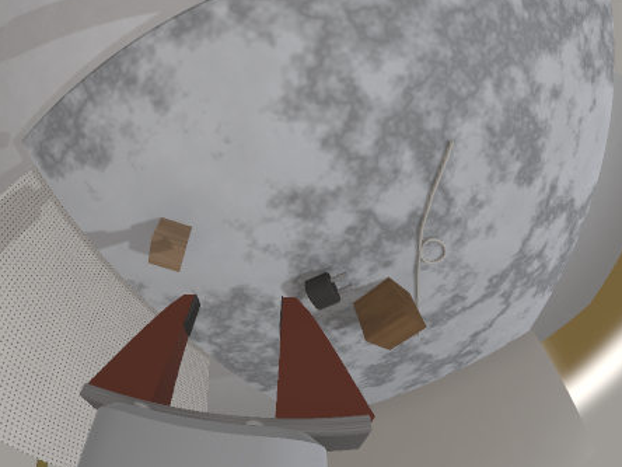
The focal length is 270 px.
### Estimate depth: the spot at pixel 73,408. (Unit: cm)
around 28.8cm

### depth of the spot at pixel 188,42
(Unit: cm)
around 12.2cm

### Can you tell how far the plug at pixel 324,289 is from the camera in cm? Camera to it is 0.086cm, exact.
I think there's been a mix-up: it looks like 23.4cm, not 0.086cm.

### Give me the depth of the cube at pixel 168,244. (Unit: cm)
around 17.4cm

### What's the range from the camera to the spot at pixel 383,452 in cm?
around 47.6cm

